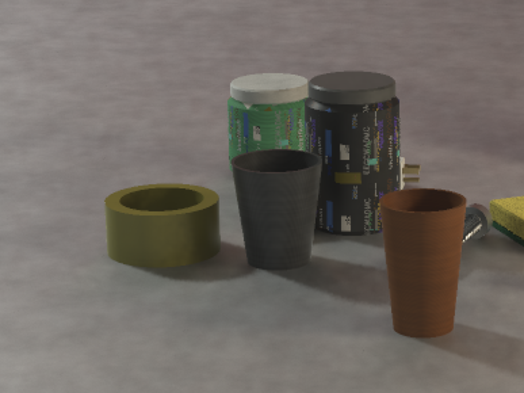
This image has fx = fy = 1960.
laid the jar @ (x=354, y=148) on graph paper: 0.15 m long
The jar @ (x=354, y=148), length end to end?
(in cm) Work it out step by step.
Physical size = 15.0 cm (from the question)
Answer: 15.0 cm
